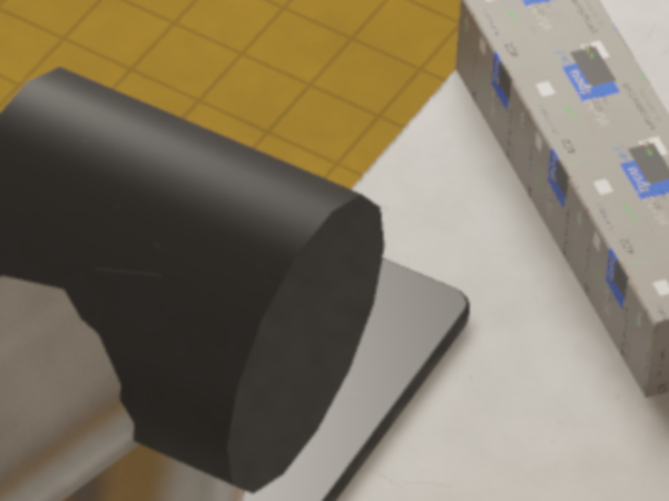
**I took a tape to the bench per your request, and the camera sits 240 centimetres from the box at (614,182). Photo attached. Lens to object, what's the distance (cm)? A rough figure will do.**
240

